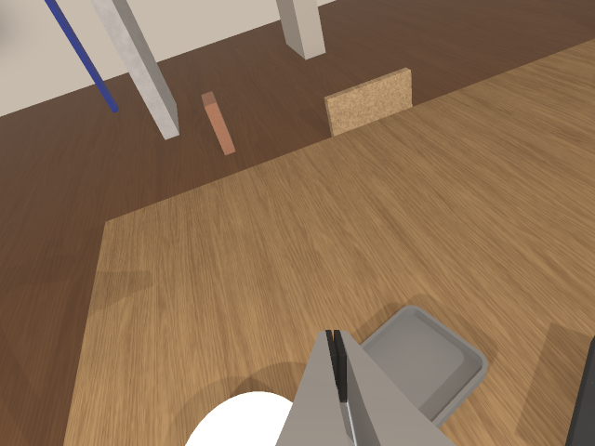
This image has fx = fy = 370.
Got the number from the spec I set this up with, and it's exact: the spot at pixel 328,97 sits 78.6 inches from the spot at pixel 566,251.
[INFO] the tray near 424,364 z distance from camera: 18.1 inches.
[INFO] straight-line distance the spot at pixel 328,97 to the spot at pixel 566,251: 78.6 inches.
